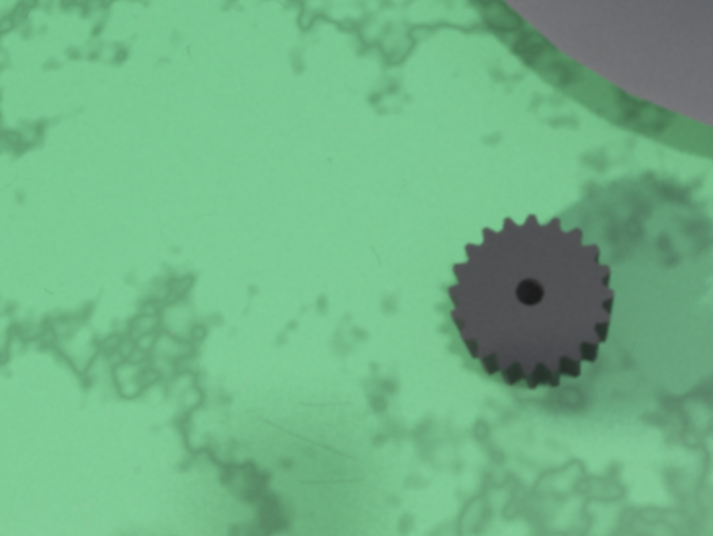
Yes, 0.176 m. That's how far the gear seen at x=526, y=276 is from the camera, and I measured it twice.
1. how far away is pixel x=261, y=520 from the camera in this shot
0.193 m.
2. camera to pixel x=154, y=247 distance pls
0.216 m.
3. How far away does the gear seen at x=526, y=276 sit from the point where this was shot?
0.176 m.
